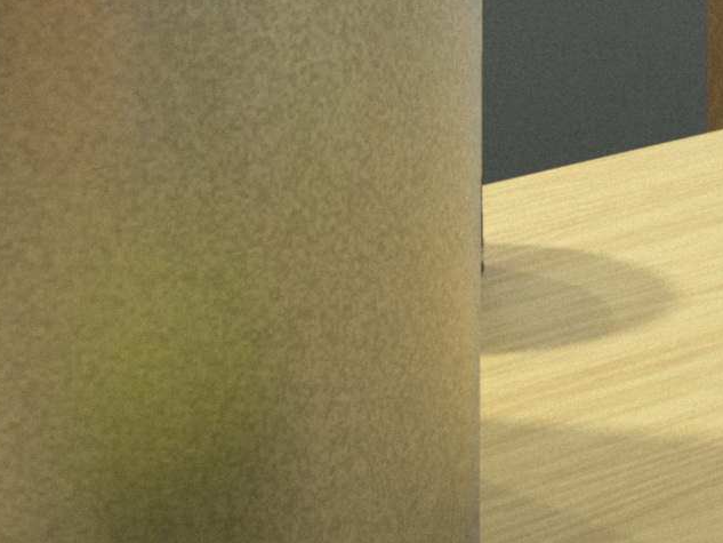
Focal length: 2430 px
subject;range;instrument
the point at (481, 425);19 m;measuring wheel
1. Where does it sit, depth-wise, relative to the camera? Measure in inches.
19 m can't be right. It looks like about 19in.
